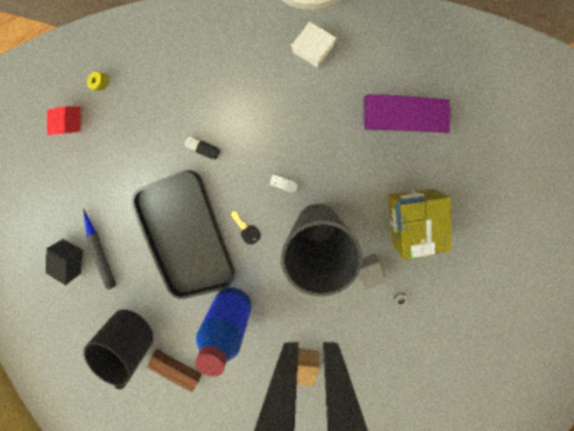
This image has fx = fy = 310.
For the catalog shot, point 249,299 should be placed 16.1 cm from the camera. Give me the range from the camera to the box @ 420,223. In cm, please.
29.9
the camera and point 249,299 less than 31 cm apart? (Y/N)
N
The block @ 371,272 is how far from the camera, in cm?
33.9
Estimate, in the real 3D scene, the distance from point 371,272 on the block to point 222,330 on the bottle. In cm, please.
17.5
